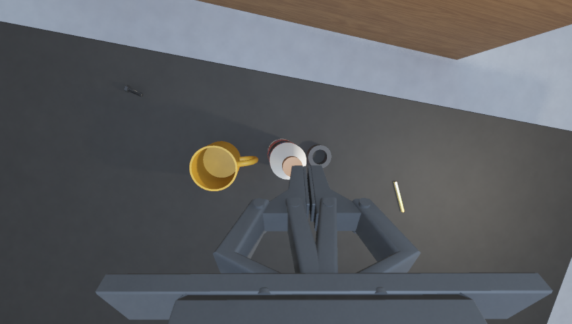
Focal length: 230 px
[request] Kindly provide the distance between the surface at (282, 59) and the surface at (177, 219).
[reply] around 82.9 cm
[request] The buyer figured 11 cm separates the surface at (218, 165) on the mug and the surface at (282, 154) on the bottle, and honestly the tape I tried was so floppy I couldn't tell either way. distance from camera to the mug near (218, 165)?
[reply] around 47.7 cm
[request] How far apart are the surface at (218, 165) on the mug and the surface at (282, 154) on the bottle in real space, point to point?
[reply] around 18 cm
